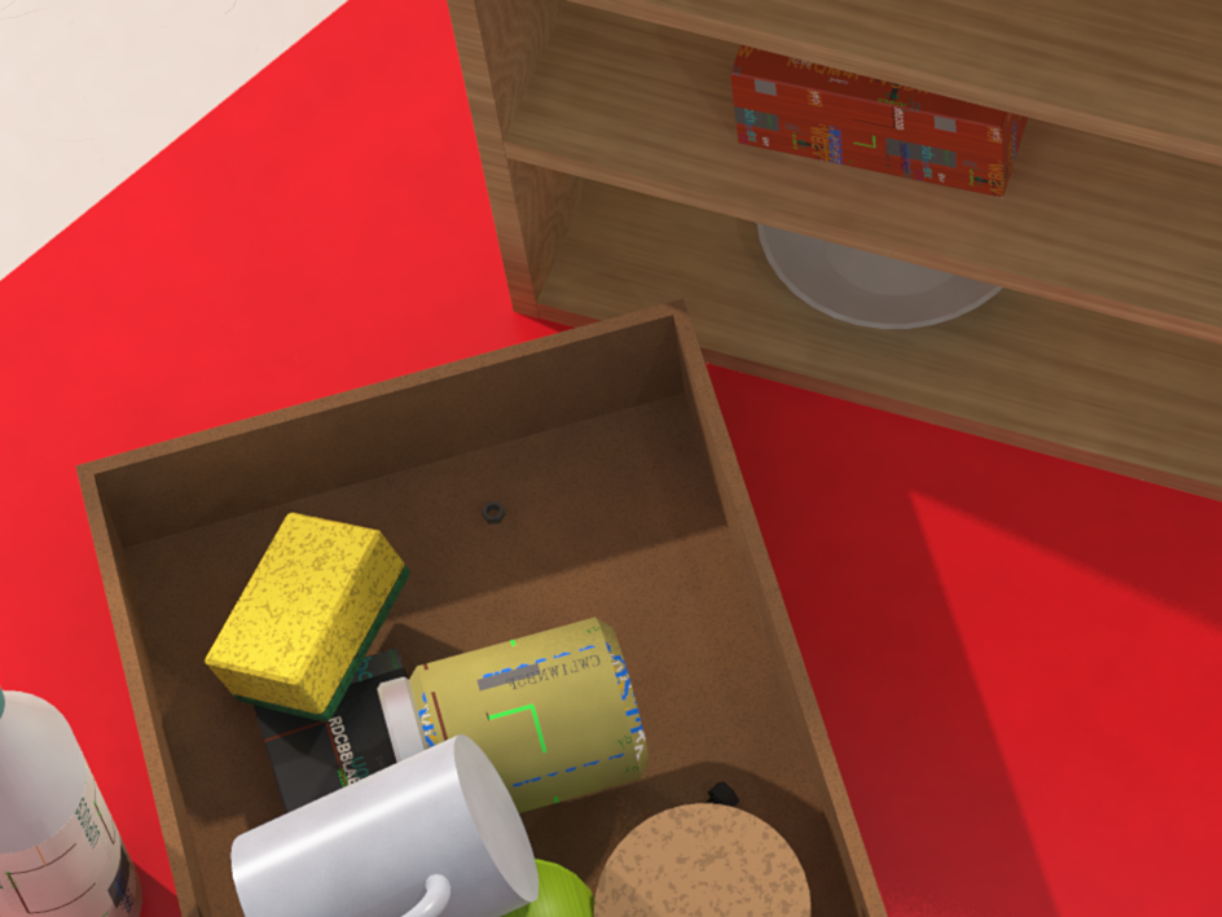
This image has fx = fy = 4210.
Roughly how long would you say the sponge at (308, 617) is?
0.1 m
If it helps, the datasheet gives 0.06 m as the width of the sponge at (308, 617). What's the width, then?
0.06 m
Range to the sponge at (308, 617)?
1.81 m
